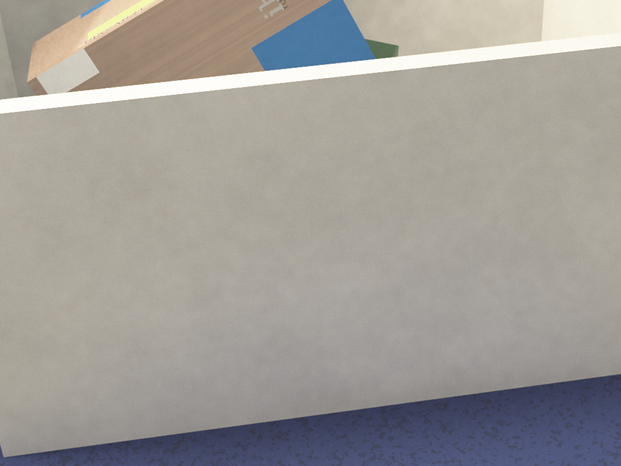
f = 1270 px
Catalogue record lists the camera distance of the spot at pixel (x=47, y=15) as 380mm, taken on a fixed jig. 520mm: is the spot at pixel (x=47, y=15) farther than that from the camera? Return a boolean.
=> False
